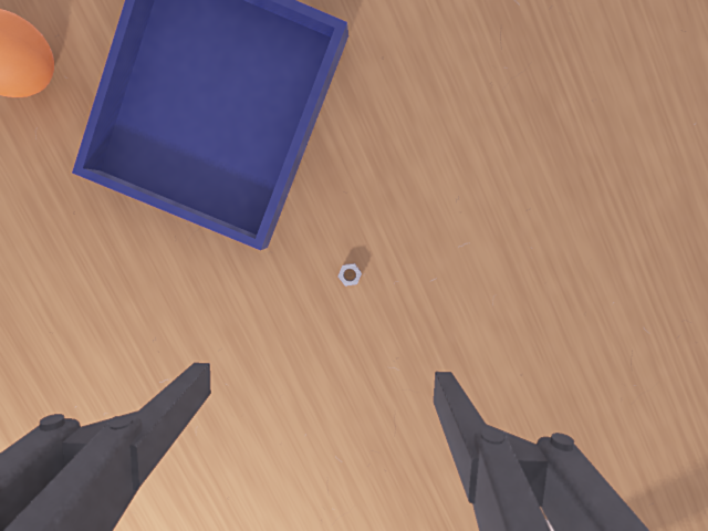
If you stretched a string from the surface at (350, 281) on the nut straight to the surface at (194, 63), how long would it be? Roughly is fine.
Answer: The distance is about 0.24 m.
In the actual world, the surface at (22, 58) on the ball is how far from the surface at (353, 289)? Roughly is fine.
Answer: Looks like 0.33 m.
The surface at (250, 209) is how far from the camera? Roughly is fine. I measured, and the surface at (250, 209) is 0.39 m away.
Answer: Depth: 0.39 m.
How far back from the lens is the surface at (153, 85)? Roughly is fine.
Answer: The camera is 0.38 m from the surface at (153, 85).
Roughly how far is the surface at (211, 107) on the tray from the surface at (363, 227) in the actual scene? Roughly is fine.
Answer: 0.18 m
